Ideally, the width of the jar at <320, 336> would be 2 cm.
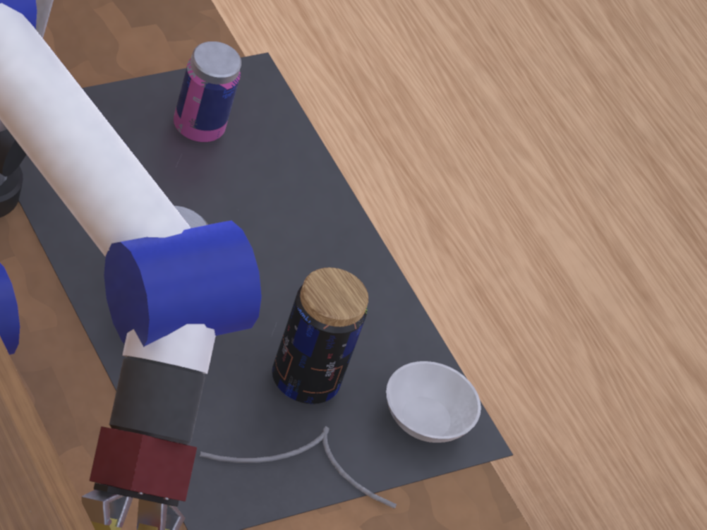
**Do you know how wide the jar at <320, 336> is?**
7 cm

